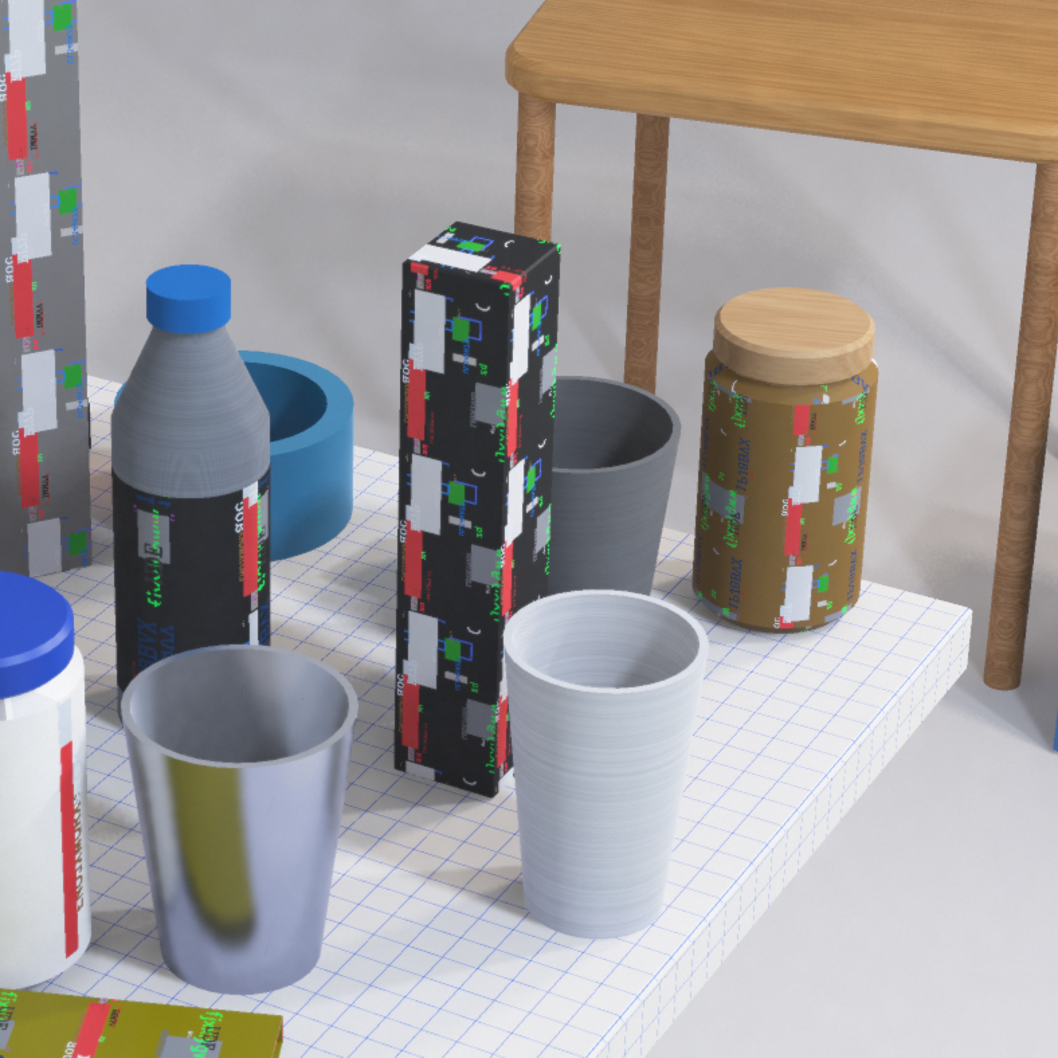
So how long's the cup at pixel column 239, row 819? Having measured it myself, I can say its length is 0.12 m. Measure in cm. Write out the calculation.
Real size ≈ 12.0 cm (your figure)
Answer: 12.0 cm
